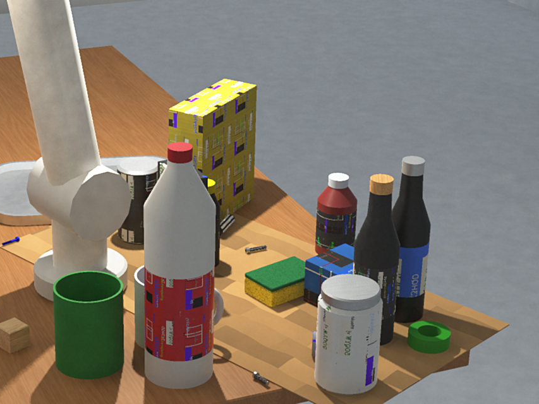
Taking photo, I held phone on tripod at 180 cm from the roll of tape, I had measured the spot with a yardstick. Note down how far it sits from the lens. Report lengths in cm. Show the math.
Distance from the camera = 180.0 cm (as stated)
No estimate is needed, so the answer is 180.0 cm.
